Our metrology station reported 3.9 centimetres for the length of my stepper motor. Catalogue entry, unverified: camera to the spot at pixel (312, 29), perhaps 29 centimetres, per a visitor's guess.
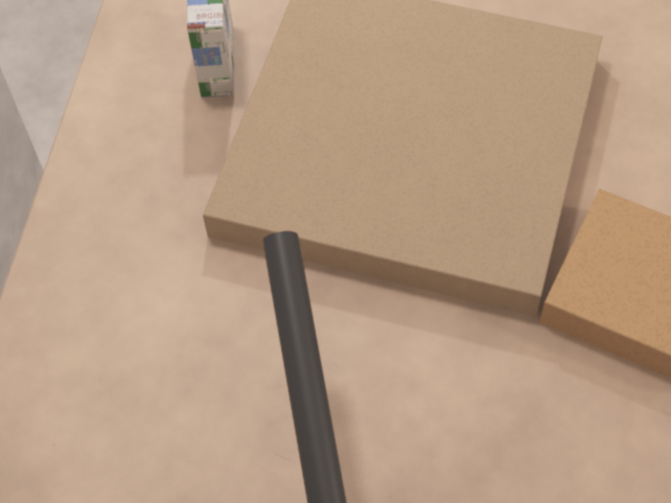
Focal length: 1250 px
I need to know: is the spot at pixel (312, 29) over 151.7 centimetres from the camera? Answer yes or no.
no
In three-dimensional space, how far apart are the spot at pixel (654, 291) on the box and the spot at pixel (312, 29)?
Looks like 33.2 centimetres.
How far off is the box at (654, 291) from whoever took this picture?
84.5 centimetres from the camera.
